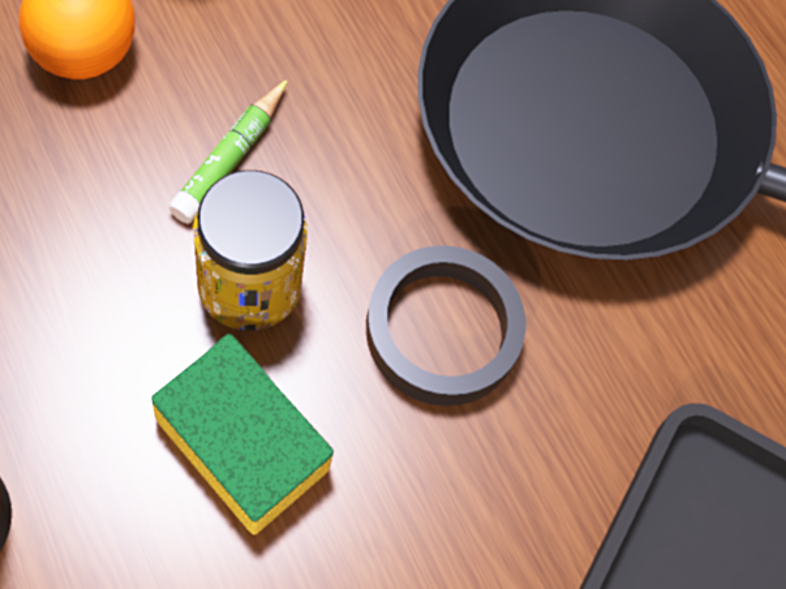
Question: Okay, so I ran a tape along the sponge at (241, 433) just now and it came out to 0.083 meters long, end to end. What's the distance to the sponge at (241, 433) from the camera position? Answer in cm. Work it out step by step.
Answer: True span ≈ 8.3 cm (given)
Opposite edges: (187, 366), (297, 497)
Apparent span = √((297 − 187)² + (497 − 366)²) = 171 px
Focal length ≈ 1370 px
Depth = focal length × true span ÷ apparent span = 1370 × 8.3 ÷ 171 = 66.5 cm
